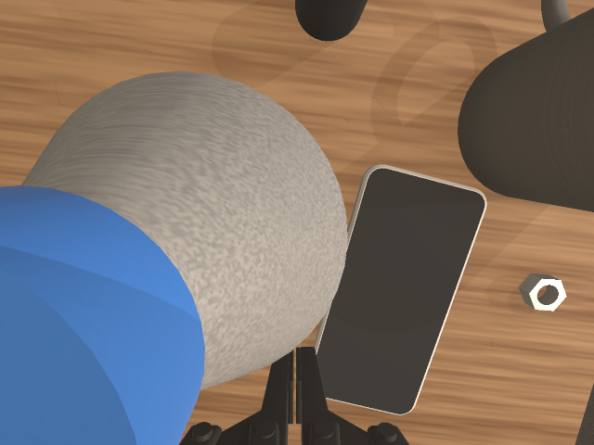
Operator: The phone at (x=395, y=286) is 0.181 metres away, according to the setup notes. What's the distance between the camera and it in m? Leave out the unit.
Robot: 0.181
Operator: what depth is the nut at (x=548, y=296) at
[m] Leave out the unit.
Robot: 0.186
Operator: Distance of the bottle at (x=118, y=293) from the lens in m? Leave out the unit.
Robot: 0.02
